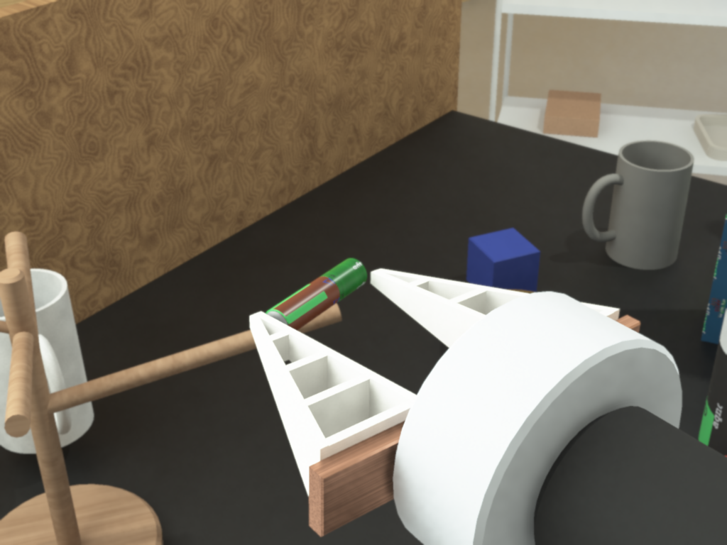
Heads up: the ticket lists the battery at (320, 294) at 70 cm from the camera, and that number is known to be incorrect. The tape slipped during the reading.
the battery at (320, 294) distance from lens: 33.4 cm
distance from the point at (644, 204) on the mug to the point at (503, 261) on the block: 15.4 cm
